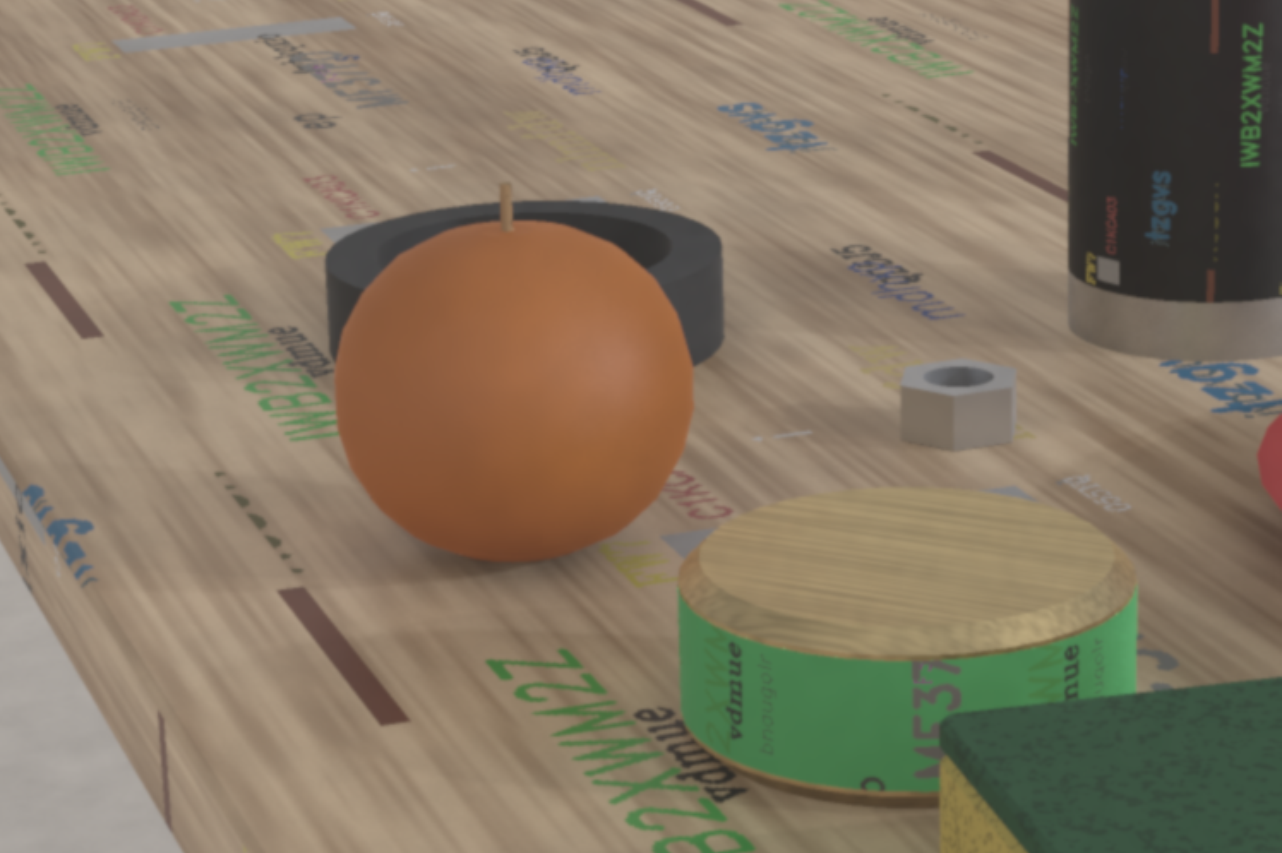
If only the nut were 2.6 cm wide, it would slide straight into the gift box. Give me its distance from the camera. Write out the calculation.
Actual span ≈ 2.6 cm
Endpoints: (900, 405), (1015, 405)
Apparent span = 1015 − 900 = 115 px
Focal length ≈ 3850 px
Depth = focal length × actual span / apparent span = 3850 × 2.6 / 115 = 87.0 cm
